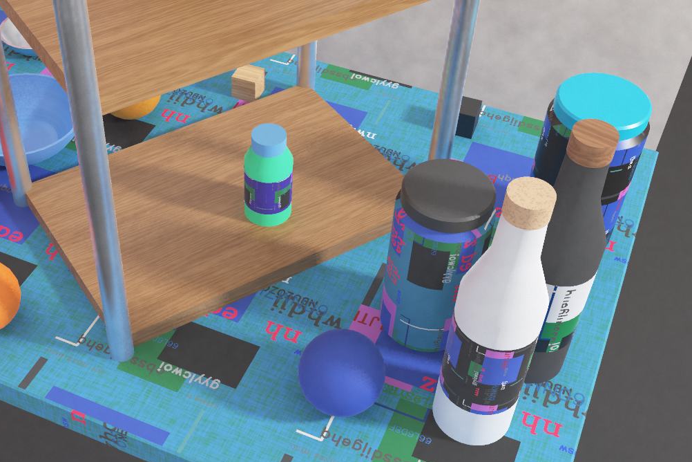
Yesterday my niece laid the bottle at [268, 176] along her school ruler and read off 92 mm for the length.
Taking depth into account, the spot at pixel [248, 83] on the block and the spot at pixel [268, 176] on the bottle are 207 mm apart.
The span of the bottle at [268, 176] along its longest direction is 92 mm.
